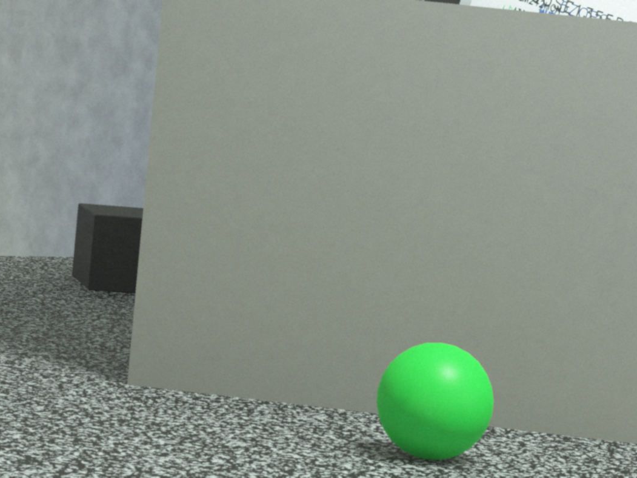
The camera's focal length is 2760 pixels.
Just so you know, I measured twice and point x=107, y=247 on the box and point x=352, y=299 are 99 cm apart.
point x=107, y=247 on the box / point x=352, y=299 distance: 99 cm.
